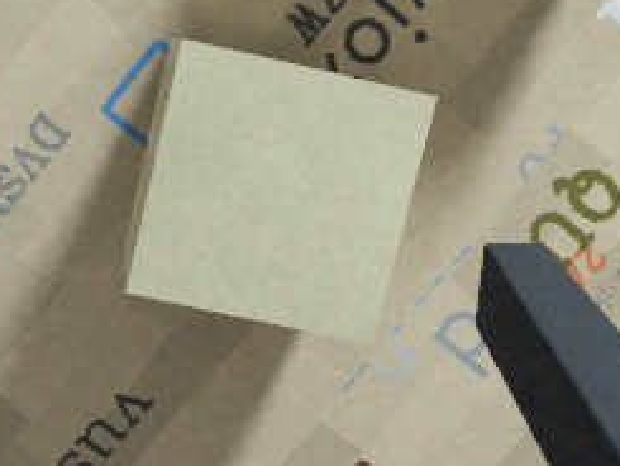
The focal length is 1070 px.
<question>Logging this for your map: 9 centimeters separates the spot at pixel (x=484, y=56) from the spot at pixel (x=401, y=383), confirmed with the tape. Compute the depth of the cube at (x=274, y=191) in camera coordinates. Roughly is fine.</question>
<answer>The depth is 23 centimeters.</answer>
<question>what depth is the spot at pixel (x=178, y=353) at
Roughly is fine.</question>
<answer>It's 28 centimeters away.</answer>
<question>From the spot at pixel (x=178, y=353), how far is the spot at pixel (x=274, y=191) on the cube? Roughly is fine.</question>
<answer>8 centimeters</answer>
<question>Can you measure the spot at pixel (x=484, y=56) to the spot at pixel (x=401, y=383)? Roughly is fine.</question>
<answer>9 centimeters</answer>
